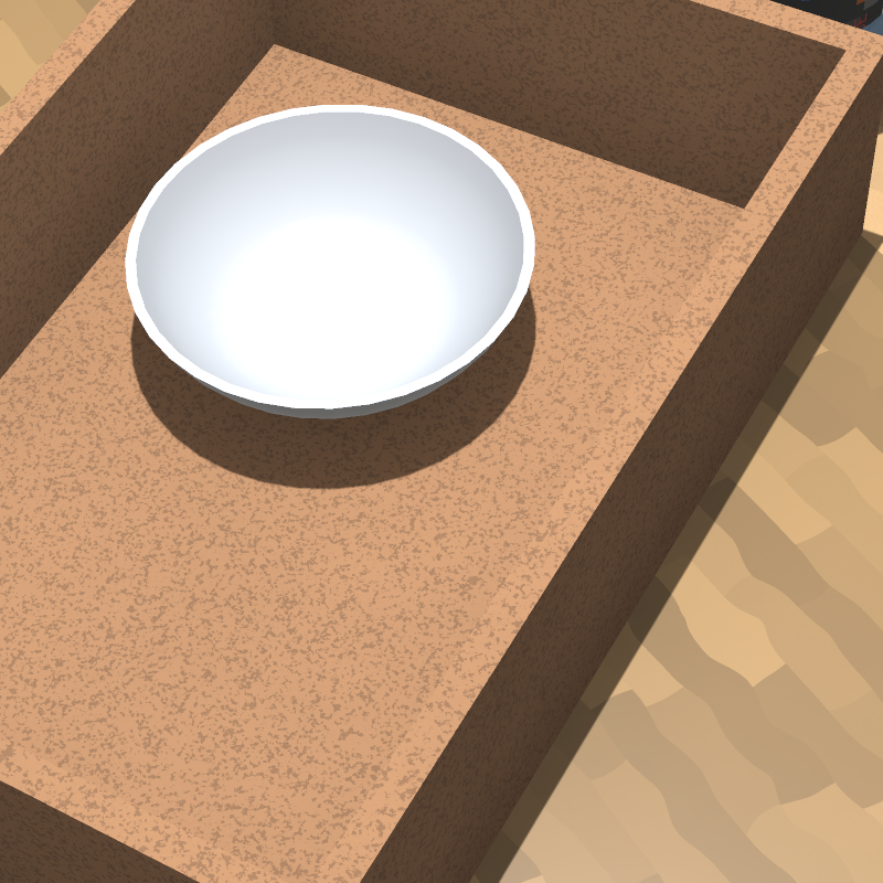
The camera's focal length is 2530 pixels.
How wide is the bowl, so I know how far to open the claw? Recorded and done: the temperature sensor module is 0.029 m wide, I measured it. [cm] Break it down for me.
Depth ≈ 69.4 cm
Opposite edges: (125, 261), (533, 261)
Size in the image = 533 - 125 = 408 px
True size = depth · size in the image / focal length = 69.4 · 408 / 2530 = 11.2 cm
